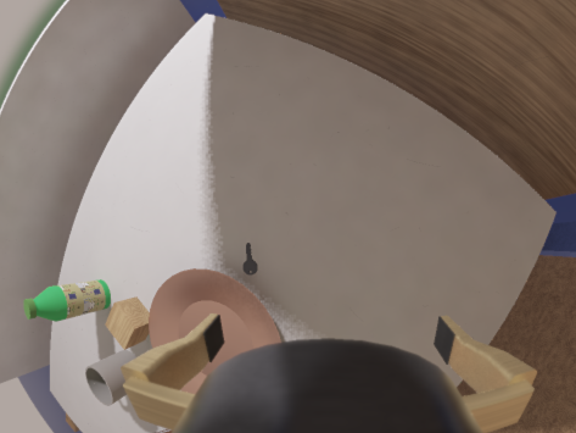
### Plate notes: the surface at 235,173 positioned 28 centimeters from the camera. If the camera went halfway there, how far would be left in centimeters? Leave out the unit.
14

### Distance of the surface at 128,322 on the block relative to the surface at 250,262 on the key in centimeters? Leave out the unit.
16.7

